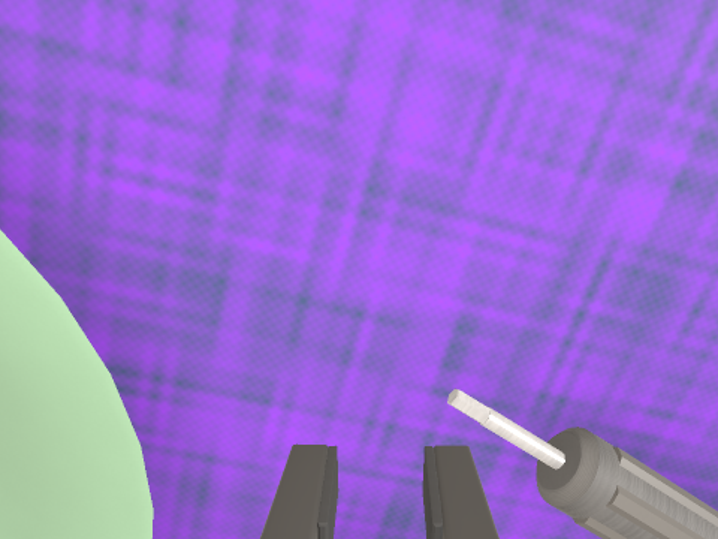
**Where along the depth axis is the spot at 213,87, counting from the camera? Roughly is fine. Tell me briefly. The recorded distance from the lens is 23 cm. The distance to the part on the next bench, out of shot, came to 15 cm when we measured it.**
The depth is 23 cm.

